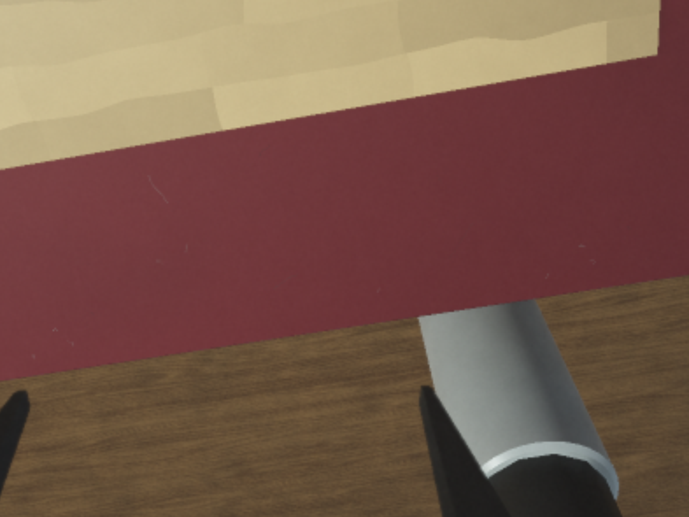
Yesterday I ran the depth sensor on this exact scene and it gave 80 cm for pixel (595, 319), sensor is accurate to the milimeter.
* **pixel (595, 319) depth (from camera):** 80 cm.
